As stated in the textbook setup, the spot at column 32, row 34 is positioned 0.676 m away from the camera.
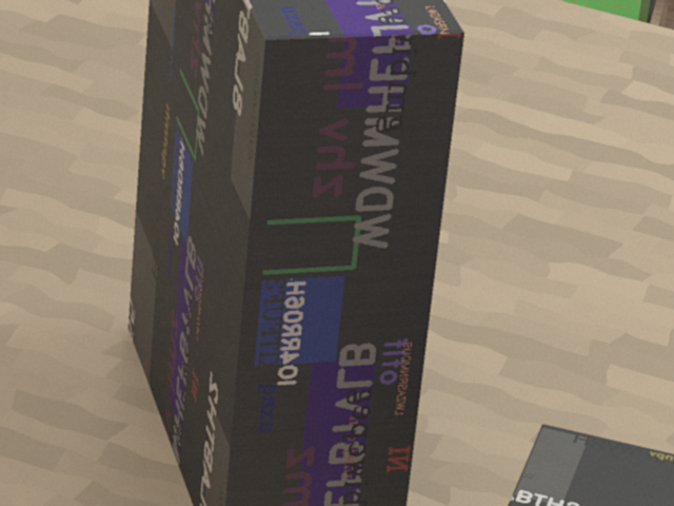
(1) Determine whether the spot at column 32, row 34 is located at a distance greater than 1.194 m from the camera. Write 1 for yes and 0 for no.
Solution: 0
